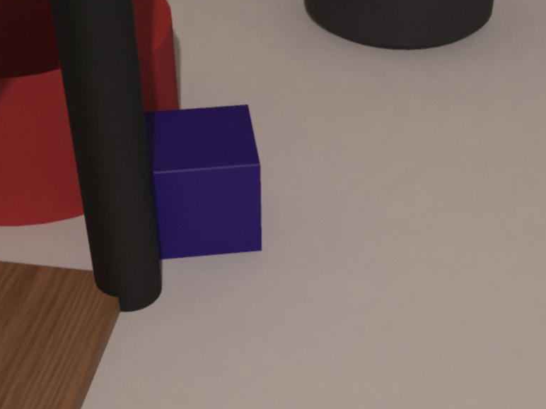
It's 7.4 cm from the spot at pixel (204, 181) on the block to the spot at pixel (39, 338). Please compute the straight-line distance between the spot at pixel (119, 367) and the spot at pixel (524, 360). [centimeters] 12.7 cm
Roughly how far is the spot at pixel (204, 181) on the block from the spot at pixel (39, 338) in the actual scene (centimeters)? 7.4 cm
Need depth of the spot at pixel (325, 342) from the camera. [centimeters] 30.9 cm
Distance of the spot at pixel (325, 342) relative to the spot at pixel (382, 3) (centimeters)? 19.6 cm
